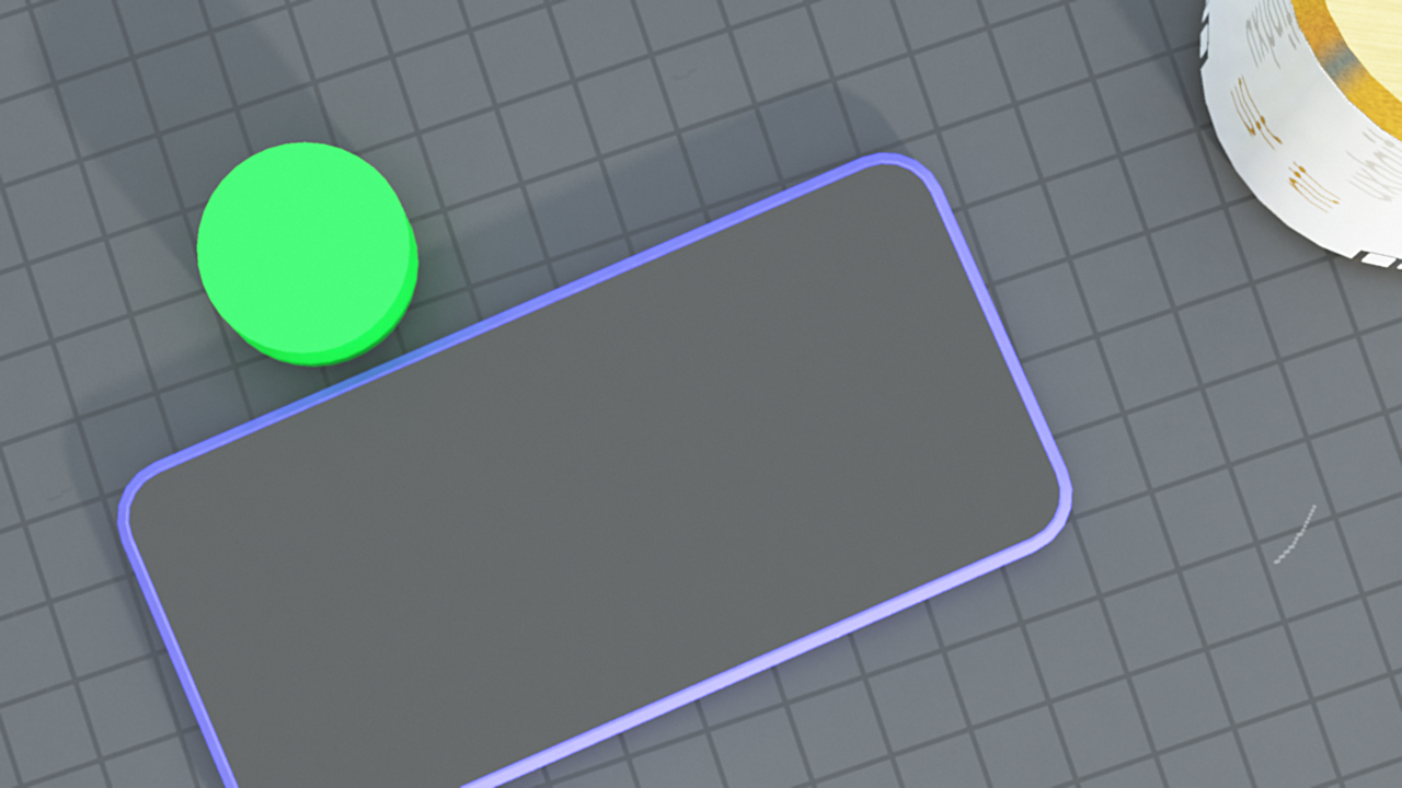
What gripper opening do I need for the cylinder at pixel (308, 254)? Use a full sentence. Width-wise, the cylinder at pixel (308, 254) comes in at 3.8 cm.
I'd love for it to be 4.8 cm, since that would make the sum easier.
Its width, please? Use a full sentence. The cylinder at pixel (308, 254) has a width of 3.8 cm.
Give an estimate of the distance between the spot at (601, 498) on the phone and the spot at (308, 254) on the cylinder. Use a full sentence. A string stretched from the spot at (601, 498) on the phone to the spot at (308, 254) on the cylinder would measure 6.4 cm.
